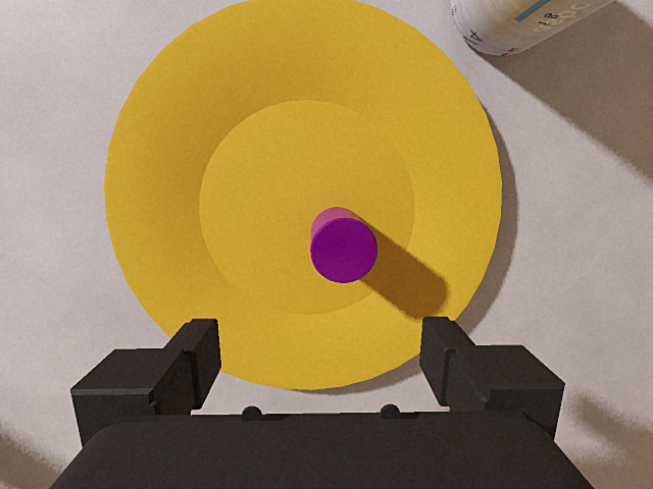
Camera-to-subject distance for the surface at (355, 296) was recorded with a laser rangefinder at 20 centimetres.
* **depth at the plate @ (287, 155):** 18 centimetres.
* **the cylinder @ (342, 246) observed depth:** 15 centimetres.
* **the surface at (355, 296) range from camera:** 20 centimetres.
